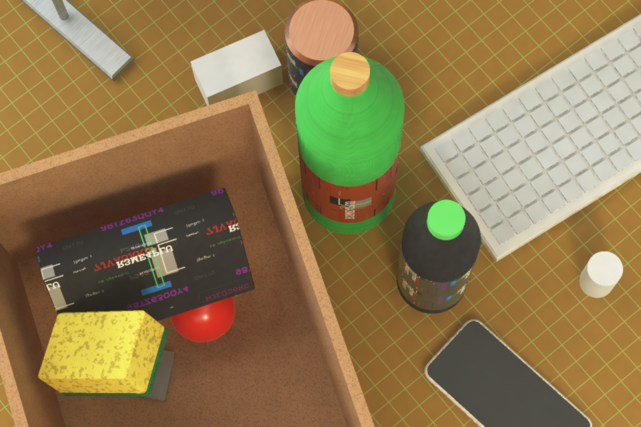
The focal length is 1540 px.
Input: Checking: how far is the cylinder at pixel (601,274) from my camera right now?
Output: 1.38 meters
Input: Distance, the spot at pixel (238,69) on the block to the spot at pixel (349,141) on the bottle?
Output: 0.26 meters
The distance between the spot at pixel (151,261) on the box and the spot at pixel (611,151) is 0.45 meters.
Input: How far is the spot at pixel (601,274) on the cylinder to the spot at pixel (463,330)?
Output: 0.13 meters
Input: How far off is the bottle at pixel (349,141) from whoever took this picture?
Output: 1.2 meters
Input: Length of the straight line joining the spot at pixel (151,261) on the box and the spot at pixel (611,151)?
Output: 0.45 meters
